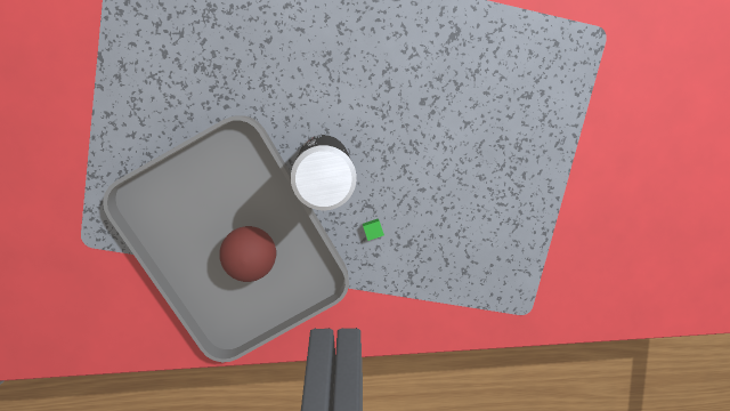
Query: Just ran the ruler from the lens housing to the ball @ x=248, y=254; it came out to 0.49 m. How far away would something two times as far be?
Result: Going by the figure you gave, it's 0.98 m.
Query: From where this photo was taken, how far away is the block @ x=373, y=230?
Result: It's 0.54 m away.
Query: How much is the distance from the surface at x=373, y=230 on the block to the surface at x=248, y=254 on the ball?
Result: I get 0.14 m.
